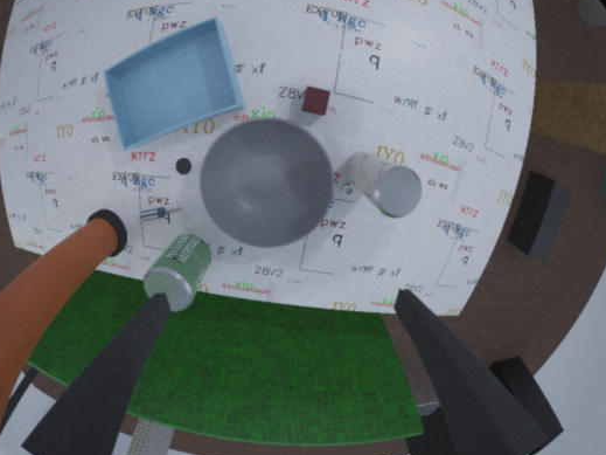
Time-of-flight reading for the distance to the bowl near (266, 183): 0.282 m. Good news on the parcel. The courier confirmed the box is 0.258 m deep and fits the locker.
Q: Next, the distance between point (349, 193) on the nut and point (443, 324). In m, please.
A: 0.239 m
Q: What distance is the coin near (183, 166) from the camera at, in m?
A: 0.268 m
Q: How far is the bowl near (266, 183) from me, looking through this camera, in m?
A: 0.282 m
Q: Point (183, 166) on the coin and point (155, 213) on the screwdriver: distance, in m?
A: 0.07 m
